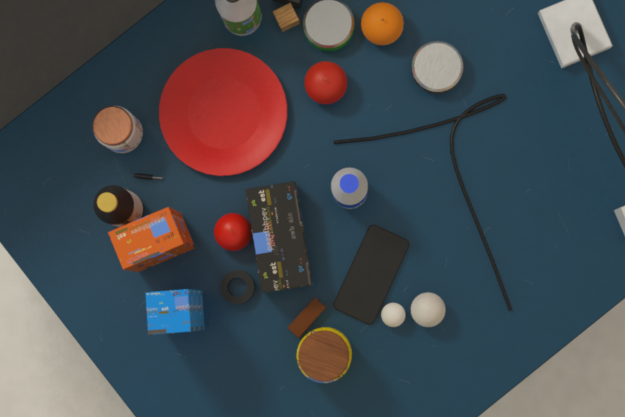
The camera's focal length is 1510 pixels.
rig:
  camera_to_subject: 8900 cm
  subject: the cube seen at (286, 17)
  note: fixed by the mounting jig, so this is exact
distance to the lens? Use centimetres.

8900 cm can't be right. It looks like about 250 cm.

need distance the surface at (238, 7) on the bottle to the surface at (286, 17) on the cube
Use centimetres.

Approximately 15 cm

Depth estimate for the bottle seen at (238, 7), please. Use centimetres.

Approximately 236 cm

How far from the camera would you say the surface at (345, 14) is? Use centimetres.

Approximately 249 cm

